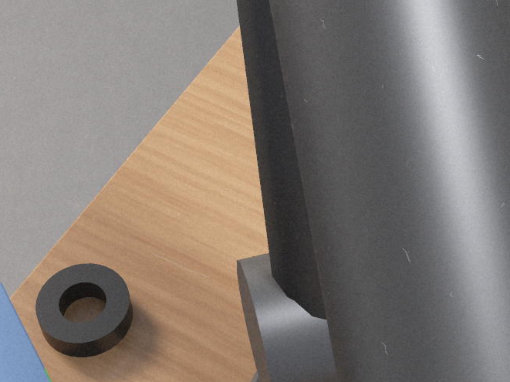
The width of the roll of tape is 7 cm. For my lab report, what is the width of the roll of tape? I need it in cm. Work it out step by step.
Real span ≈ 7.0 cm (your figure)
Answer: 7.0 cm
